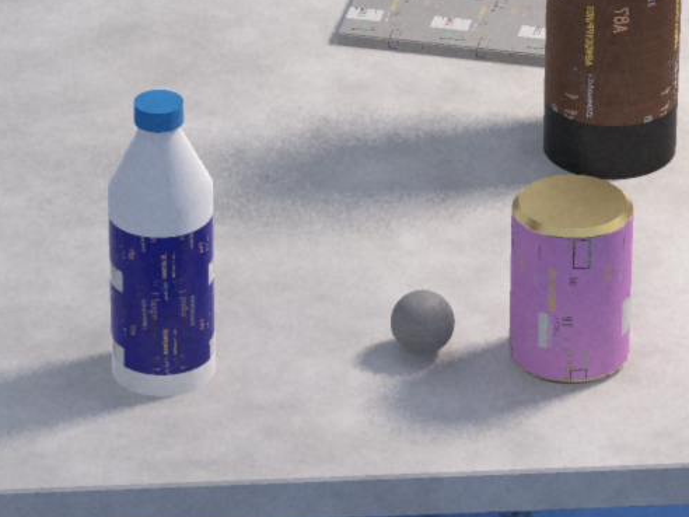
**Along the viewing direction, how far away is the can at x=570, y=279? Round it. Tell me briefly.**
Roughly 324 centimeters from the viewpoint.

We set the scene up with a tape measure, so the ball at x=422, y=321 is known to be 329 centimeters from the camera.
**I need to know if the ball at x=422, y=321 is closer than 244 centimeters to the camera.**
no

